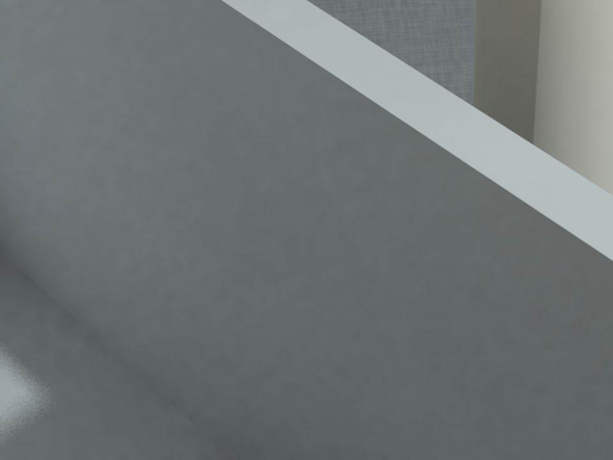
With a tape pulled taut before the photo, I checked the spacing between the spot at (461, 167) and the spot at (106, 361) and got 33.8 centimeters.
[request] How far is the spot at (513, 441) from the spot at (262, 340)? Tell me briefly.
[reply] From the spot at (513, 441) to the spot at (262, 340) it is 13.3 centimeters.
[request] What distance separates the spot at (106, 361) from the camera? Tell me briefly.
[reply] Relative to the camera, the spot at (106, 361) sits at a depth of 72.2 centimeters.
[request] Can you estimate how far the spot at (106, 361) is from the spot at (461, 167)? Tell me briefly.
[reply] The distance from the spot at (461, 167) to the spot at (106, 361) is 33.8 centimeters.
